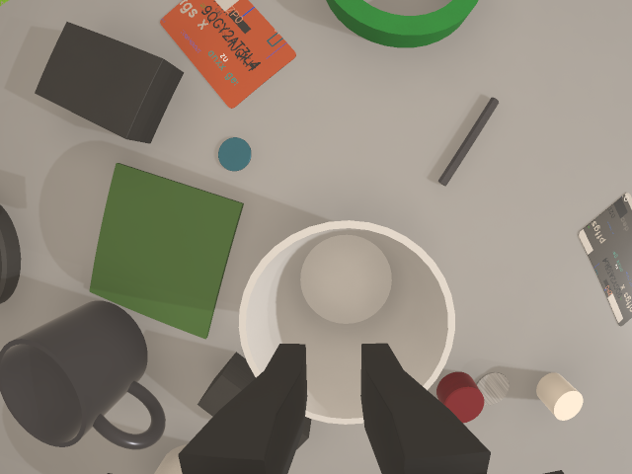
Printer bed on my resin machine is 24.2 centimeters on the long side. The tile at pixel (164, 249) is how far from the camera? 26.5 centimeters.
